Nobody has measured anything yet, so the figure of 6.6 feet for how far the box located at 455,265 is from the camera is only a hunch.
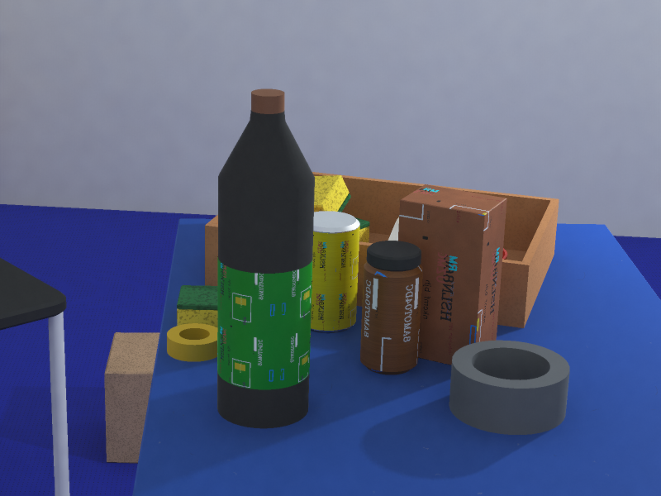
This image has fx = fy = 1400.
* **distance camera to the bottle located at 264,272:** 4.1 feet
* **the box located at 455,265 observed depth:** 4.7 feet
